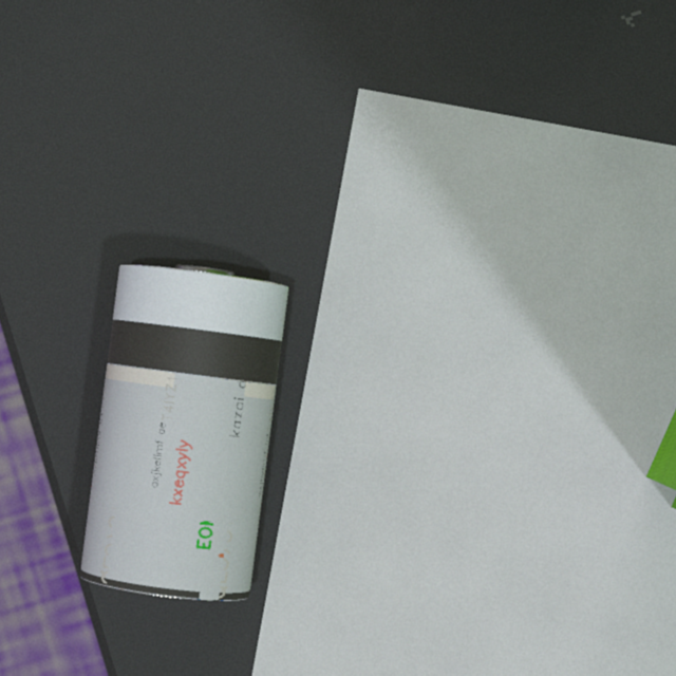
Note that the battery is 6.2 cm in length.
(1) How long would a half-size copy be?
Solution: 3.1 cm
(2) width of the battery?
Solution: 3.2 cm
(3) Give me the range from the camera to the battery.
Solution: 39.2 cm
